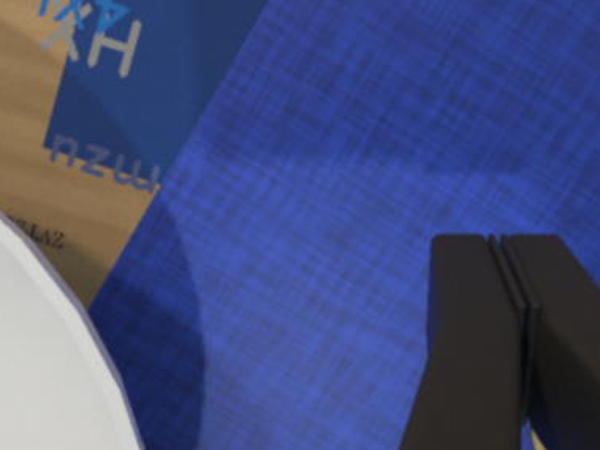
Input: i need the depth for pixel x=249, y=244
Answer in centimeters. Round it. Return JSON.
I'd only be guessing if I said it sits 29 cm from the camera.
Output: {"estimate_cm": 21}
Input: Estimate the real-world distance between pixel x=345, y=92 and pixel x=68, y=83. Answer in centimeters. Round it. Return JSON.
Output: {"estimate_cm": 7}
